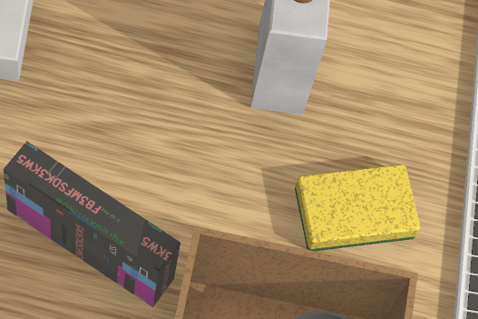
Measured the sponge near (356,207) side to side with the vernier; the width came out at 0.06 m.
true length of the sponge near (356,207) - 0.09 m
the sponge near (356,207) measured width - 0.06 m
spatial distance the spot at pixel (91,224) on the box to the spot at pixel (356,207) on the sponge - 0.22 m
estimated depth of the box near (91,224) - 1.01 m
